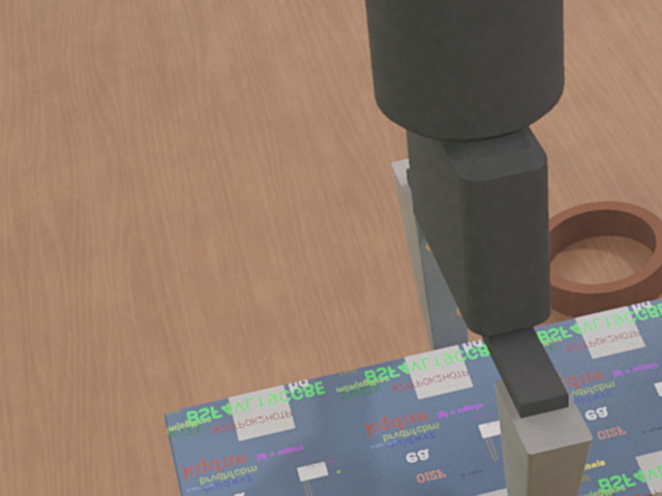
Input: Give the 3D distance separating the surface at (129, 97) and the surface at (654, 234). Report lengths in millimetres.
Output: about 515 millimetres
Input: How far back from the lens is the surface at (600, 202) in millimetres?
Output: about 1083 millimetres
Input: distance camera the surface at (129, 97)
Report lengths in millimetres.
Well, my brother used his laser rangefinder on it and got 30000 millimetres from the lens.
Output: I think there's been a mix-up: it looks like 1363 millimetres, not 30000 millimetres.
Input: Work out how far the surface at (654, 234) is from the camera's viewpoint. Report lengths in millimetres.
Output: about 1049 millimetres
